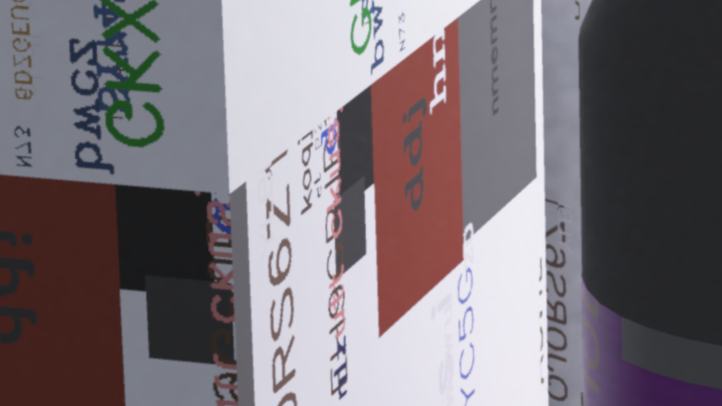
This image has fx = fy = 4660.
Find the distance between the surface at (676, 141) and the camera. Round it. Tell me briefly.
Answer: 65 cm or so.
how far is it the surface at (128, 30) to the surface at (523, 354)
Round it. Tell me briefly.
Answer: approx 16 cm
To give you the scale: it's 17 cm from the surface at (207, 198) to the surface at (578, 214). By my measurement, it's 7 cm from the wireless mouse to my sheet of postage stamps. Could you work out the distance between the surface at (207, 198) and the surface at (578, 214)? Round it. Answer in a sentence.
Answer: It's 17 cm.
